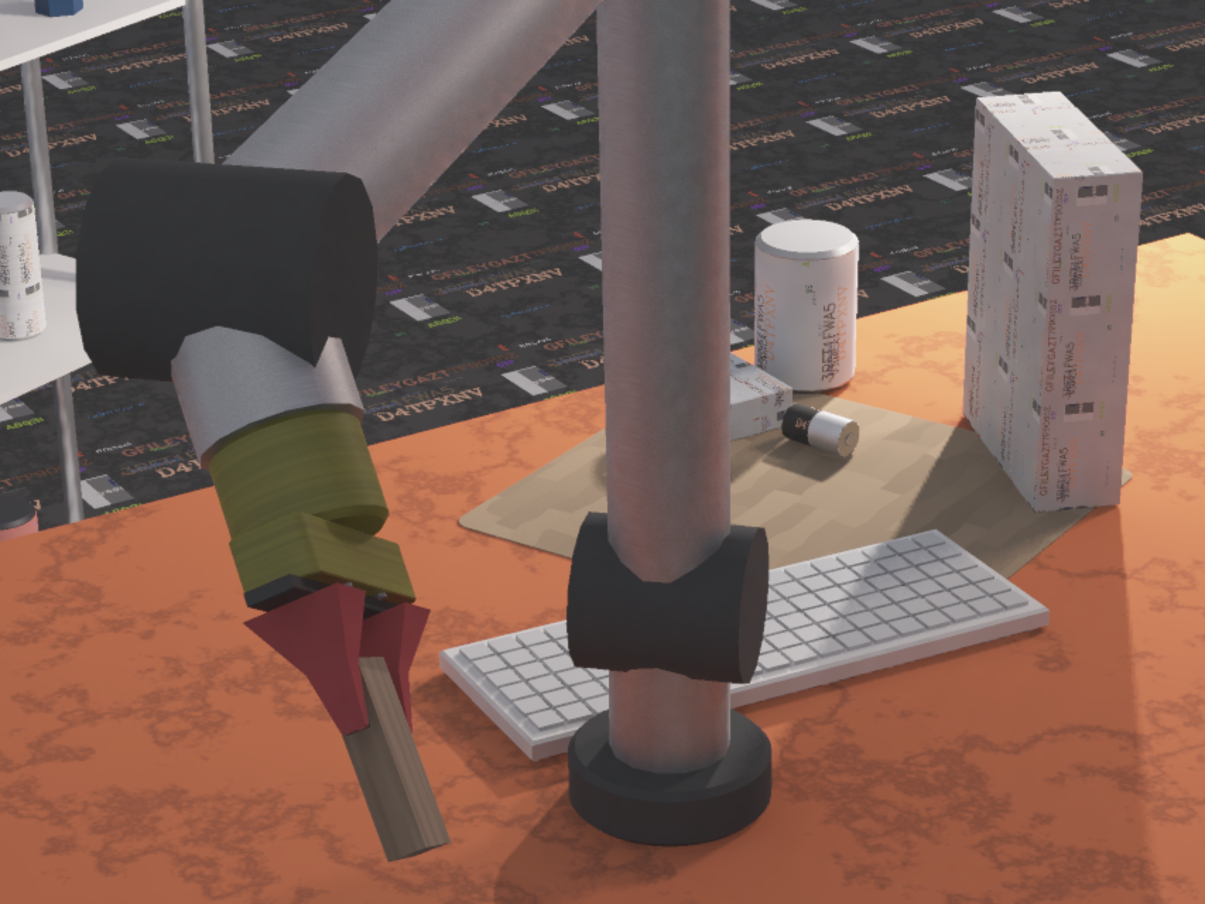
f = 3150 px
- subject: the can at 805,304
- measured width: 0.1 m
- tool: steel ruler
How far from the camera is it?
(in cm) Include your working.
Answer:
True size = 10.0 cm (given)
Opposite edges: (755, 305), (855, 308)
Size in pixels = sqrt((855 - 755)^2 + (308 - 305)^2) = 100 px
Distance = focal length * true size / size in pixels = 3150 * 10.0 / 100 = 315.0 cm
